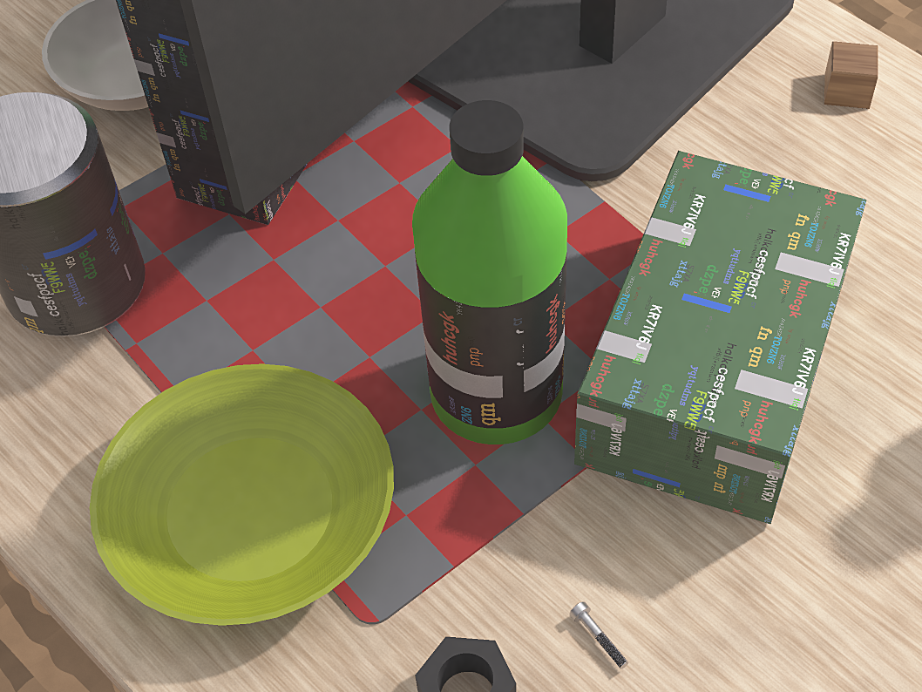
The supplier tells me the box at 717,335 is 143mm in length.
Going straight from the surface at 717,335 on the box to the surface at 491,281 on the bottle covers 103mm.
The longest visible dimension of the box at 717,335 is 143mm.
